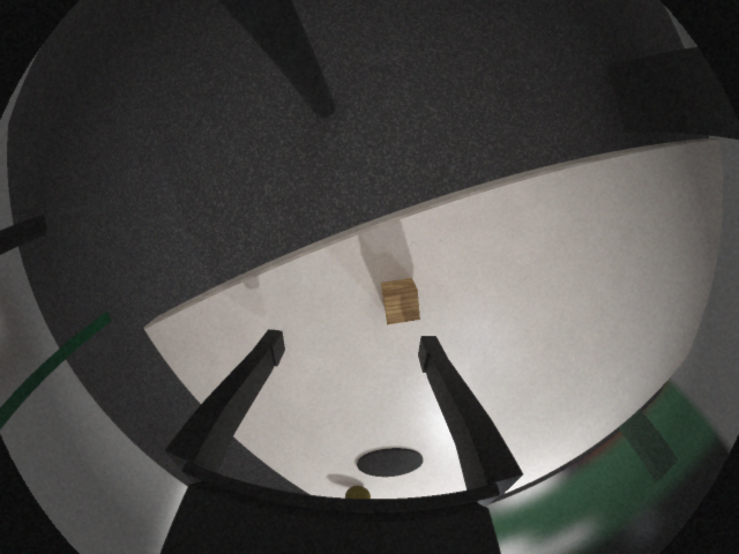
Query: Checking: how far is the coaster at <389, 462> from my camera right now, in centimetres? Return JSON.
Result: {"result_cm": 27.8}
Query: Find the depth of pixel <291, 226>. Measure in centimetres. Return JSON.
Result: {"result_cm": 96.6}
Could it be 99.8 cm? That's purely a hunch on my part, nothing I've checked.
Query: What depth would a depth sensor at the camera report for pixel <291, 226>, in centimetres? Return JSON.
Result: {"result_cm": 96.6}
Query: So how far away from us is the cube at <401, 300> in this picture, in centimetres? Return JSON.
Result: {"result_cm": 16.4}
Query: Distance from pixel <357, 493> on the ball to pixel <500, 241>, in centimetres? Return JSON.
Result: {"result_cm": 41}
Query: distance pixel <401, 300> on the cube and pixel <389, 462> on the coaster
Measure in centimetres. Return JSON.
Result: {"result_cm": 26.6}
